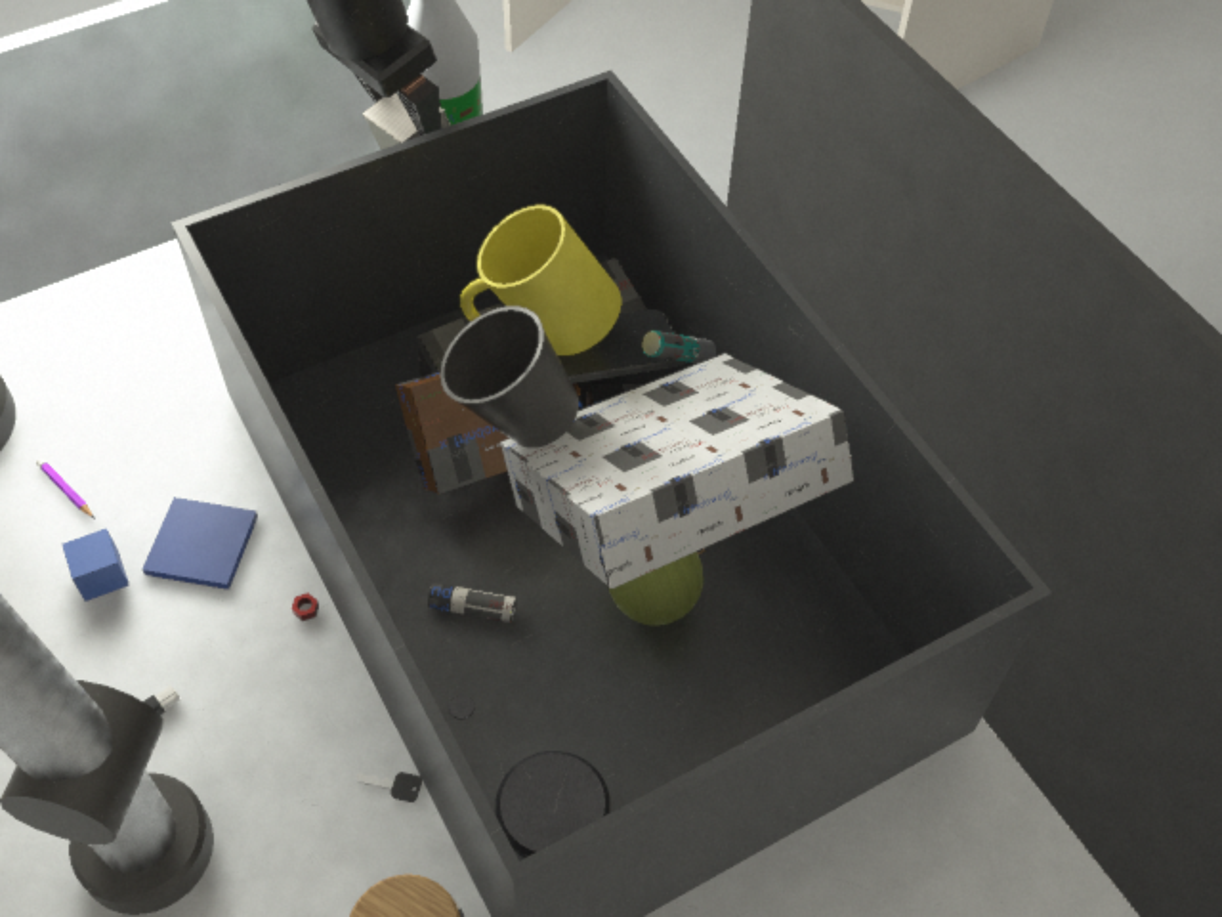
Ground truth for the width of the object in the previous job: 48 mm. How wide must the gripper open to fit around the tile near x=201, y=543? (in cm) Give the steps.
Distance from the camera ≈ 116.8 cm
Edges: (157, 535), (244, 550)
Apparent size = √((244 − 157)² + (550 − 535)²) = 88 px
Focal length ≈ 1380 px
Real size = distance from the camera × apparent size ÷ focal length = 116.8 × 88 ÷ 1380 = 7.4 cm
